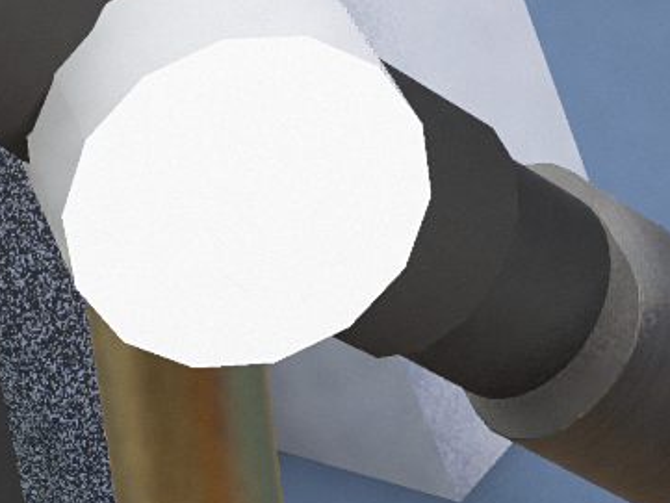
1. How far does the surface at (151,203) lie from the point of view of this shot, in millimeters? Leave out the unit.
666
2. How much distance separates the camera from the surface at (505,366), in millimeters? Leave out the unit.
754
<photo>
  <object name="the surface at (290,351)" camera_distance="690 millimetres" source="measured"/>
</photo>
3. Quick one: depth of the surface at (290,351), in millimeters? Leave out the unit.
690
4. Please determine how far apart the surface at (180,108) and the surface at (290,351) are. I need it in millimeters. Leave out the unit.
63
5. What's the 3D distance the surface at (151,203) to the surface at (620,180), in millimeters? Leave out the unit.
2226
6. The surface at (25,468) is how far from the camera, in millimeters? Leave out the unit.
2601
